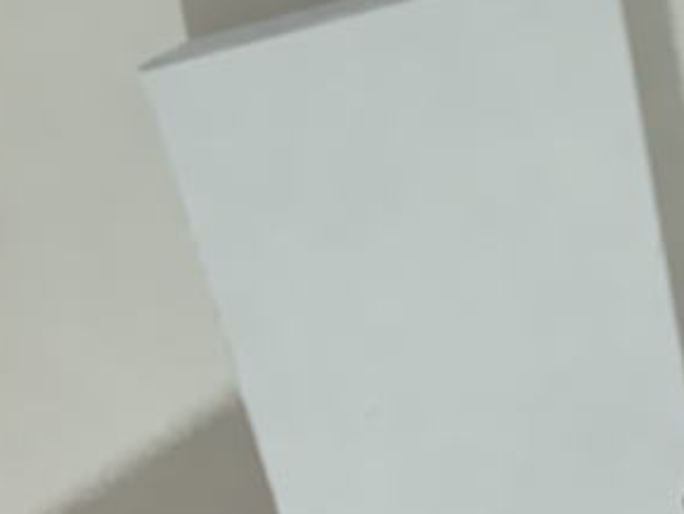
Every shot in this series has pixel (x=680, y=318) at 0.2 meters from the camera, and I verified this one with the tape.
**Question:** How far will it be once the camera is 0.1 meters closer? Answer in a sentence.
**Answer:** Going by the figure you gave, it's 0.1 meters.

